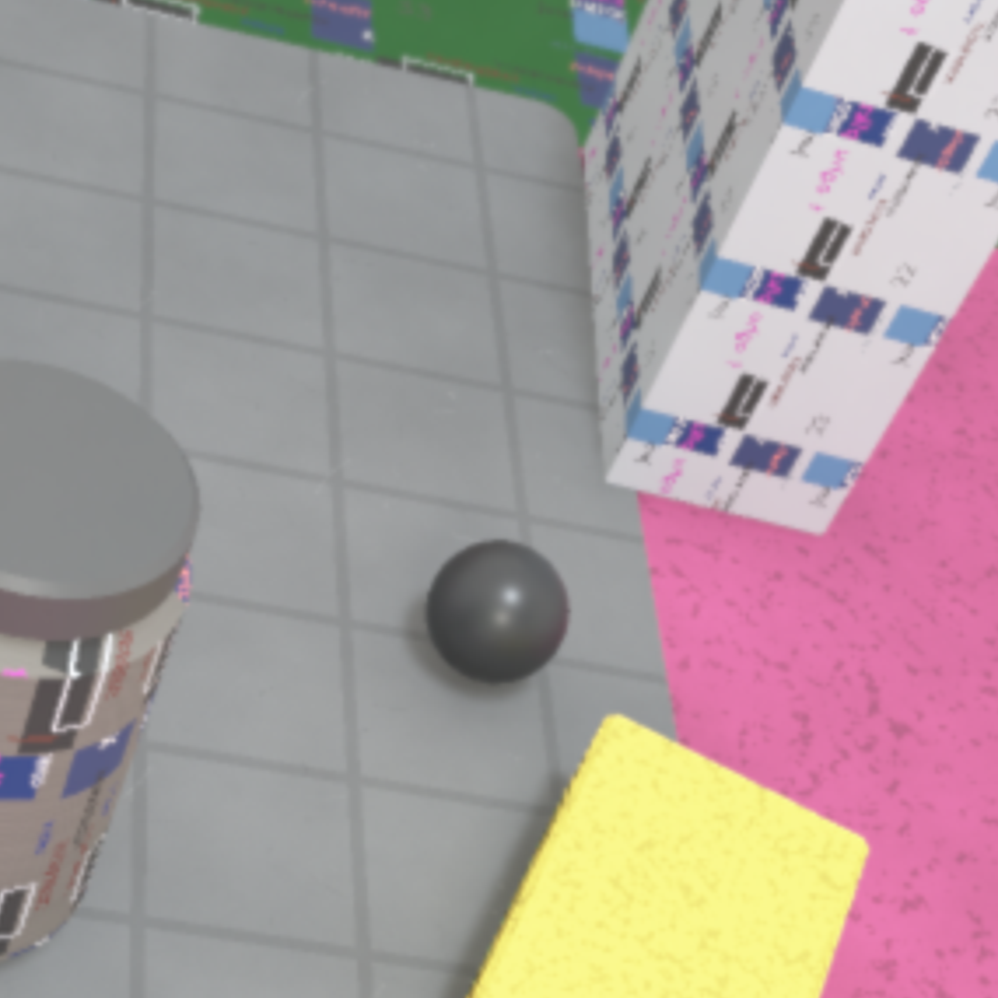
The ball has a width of 3 cm.
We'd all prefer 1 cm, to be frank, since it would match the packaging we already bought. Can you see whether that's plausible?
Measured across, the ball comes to 3 cm.
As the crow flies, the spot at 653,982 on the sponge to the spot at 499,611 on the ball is 11 cm.
